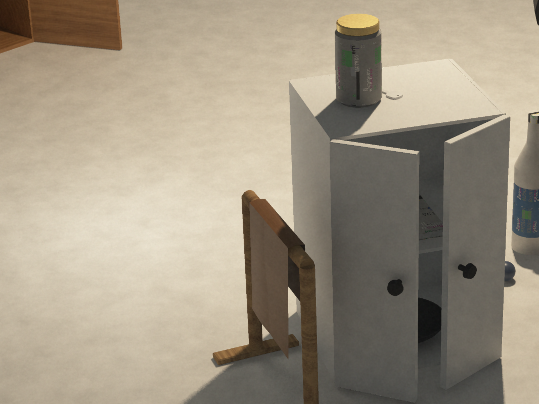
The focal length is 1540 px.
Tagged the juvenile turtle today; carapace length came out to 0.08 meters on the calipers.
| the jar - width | 0.08 meters |
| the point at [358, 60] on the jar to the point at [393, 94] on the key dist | 0.12 meters |
